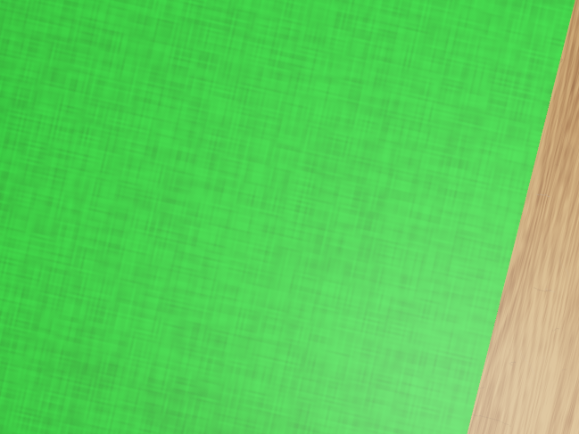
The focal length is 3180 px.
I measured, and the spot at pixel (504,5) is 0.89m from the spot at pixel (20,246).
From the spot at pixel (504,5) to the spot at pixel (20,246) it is 0.89m.
